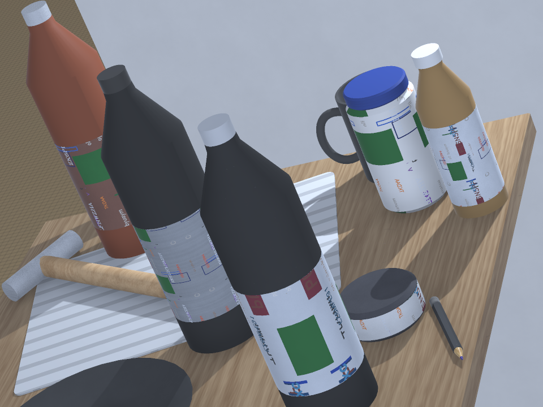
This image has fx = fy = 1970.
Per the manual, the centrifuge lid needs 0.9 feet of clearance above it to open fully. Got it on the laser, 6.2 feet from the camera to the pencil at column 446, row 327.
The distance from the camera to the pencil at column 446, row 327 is 6.2 feet.
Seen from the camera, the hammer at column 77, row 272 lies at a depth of 7.4 feet.
